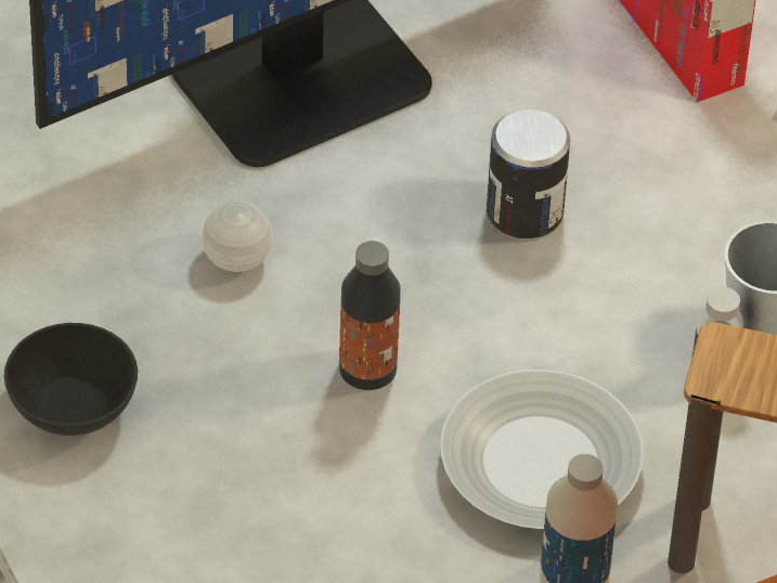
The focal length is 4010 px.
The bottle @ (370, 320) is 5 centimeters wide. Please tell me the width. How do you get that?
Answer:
Physical size ≈ 5.0 cm, as given
No estimate is needed, so the answer is 5.0 cm.
